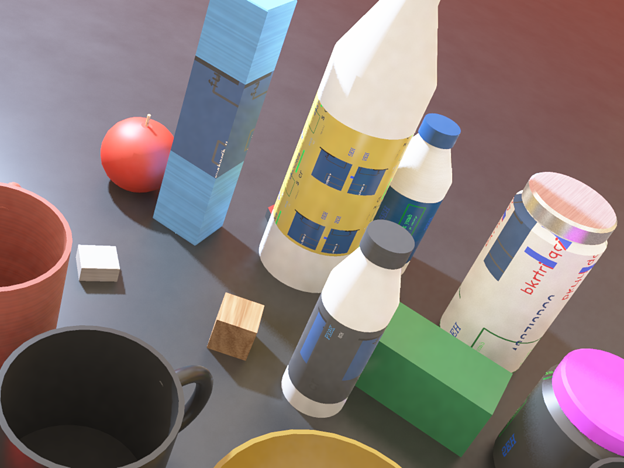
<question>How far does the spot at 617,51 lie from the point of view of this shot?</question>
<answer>1400 millimetres</answer>
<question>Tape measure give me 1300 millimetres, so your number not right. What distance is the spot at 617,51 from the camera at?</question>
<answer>1300 millimetres</answer>
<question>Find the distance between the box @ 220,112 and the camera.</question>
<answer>518 millimetres</answer>
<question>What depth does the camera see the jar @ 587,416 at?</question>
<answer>442 millimetres</answer>
